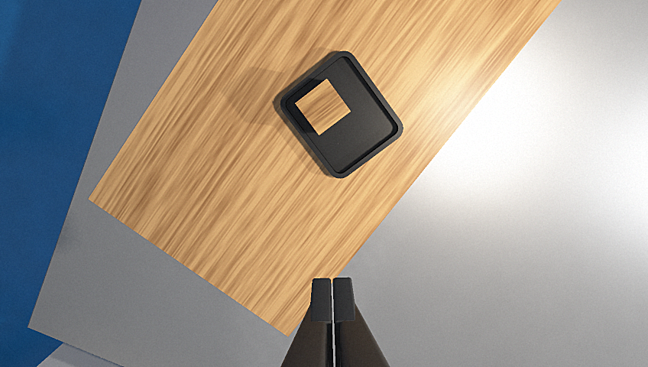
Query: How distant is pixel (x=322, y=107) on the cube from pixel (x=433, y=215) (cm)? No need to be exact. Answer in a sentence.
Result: Measured point to point, pixel (x=322, y=107) on the cube and pixel (x=433, y=215) are 17 cm apart.
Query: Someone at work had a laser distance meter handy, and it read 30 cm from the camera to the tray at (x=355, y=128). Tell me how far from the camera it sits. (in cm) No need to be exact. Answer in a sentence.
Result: Measured from the camera, the tray at (x=355, y=128) is 30 cm away.
